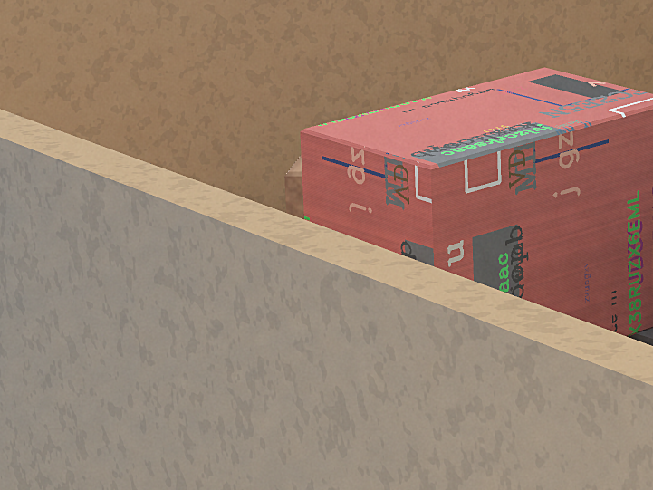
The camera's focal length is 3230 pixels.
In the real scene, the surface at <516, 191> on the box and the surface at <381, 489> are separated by 252 mm, point to point.
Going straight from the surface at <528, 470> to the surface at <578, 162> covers 305 mm.
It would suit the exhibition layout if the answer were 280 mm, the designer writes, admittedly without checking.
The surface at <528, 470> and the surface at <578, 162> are 305 mm apart.
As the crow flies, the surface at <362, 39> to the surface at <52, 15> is 111 mm.
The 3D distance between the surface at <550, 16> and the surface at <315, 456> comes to 498 mm.
